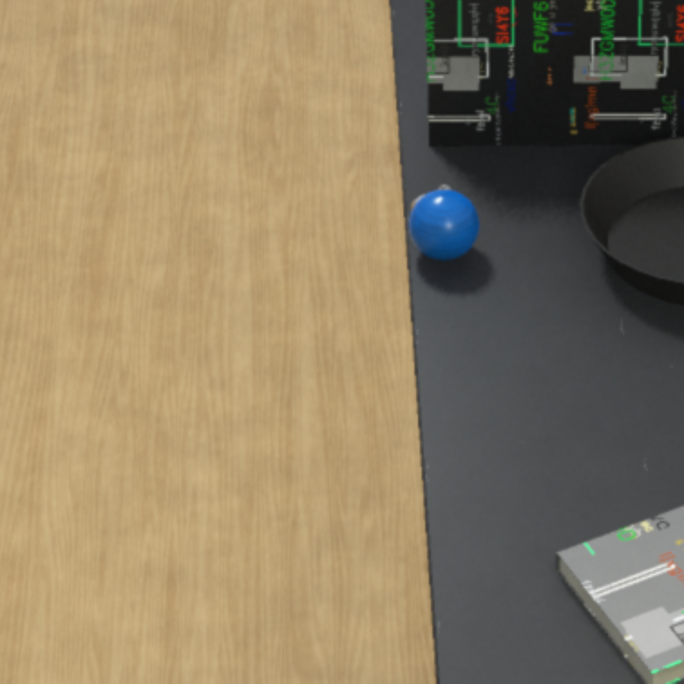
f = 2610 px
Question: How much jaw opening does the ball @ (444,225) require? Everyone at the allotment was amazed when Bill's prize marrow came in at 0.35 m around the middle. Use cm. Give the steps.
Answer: Distance: about 244.9 cm
Endpoints: (409, 225), (478, 225)
Apparent span = 478 - 409 = 69 px
True span = distance * apparent span / focal length = 244.9 * 69 / 2610 = 6.5 cm
